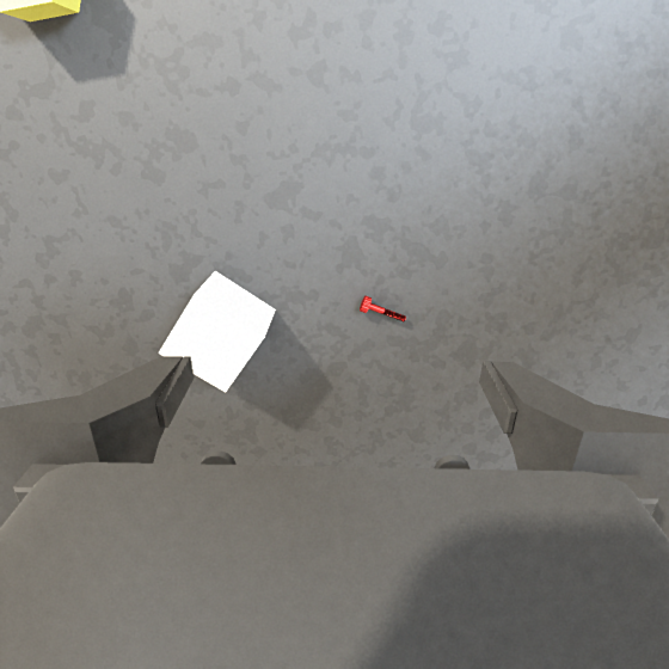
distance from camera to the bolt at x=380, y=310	8.1 inches
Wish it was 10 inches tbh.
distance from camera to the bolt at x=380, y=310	8.1 inches
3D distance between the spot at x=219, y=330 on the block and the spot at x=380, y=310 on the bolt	2.7 inches
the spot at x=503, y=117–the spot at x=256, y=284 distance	4.6 inches
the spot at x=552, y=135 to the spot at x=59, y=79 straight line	7.3 inches
